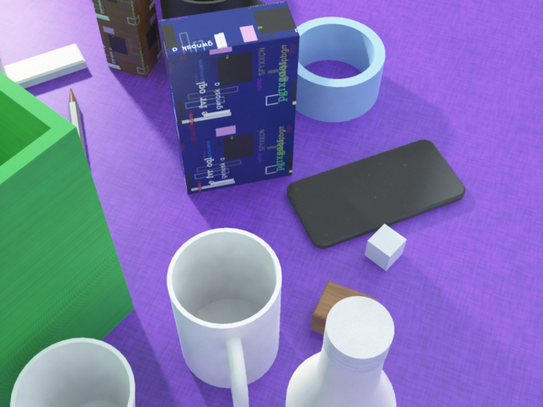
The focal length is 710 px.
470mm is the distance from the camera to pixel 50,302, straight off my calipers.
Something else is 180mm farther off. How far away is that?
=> 650mm
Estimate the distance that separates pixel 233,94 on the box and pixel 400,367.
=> Roughly 246mm
